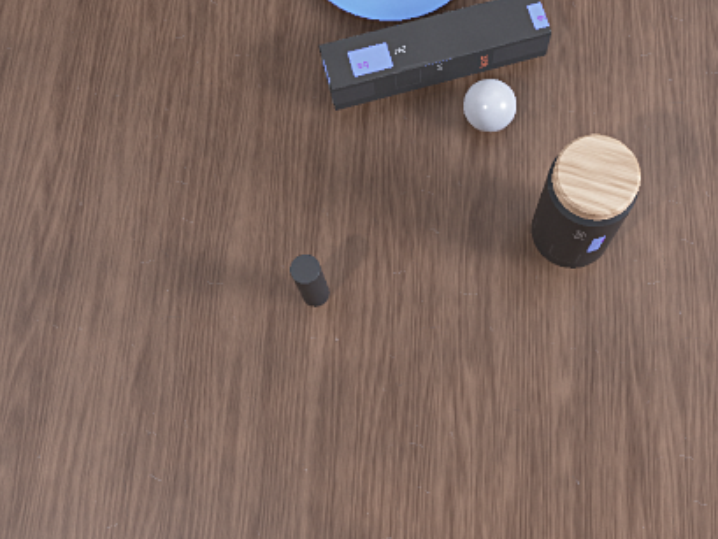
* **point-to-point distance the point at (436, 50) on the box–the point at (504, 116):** 7.8 cm
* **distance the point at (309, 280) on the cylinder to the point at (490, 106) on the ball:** 20.3 cm
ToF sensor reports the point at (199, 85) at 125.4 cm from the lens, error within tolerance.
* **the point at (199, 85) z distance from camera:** 125.4 cm
